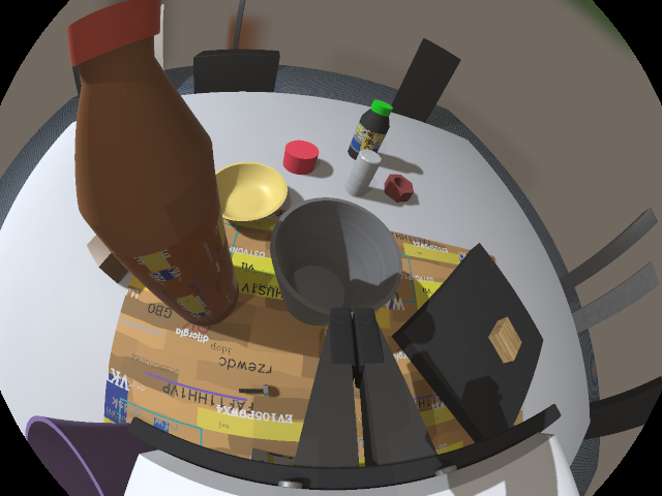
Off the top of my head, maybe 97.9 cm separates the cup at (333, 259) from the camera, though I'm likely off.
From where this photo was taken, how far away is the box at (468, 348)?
18.6 cm
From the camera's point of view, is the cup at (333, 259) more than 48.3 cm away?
no
